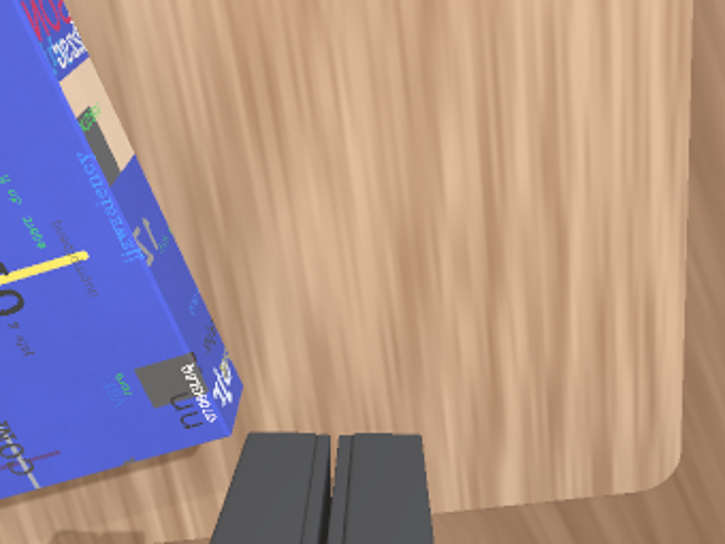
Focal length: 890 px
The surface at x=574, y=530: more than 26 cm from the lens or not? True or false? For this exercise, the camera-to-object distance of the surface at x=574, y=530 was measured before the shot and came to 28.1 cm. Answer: True.
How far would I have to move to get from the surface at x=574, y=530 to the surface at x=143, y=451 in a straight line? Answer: The segment joining the surface at x=574, y=530 and the surface at x=143, y=451 has a length of 13.4 cm.
